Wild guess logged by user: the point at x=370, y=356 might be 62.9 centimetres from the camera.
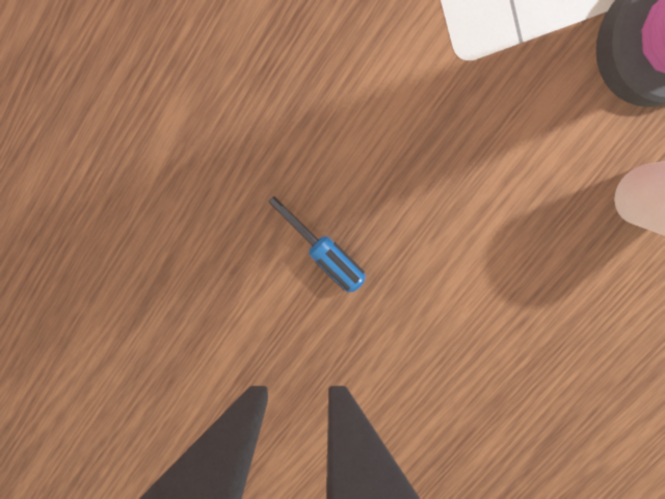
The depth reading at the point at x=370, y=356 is 33.4 centimetres.
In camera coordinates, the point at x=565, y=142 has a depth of 29.3 centimetres.
